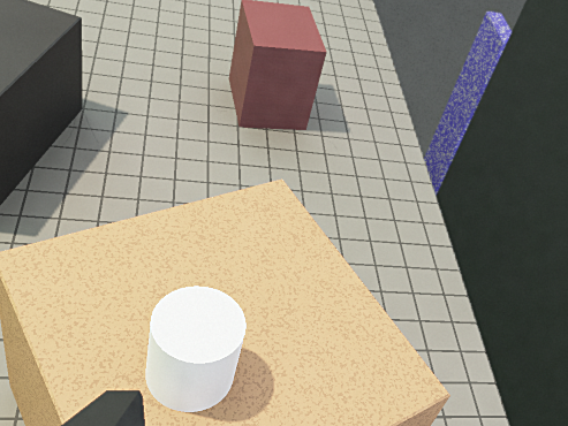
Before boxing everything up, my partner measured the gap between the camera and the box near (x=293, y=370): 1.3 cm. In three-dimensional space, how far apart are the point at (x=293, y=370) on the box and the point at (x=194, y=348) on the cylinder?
4.6 cm

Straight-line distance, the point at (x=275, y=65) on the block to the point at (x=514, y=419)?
77.1 cm

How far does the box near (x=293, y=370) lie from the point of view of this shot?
That 1.3 cm doesn't fit this picture. I'd estimate 23.9 cm.

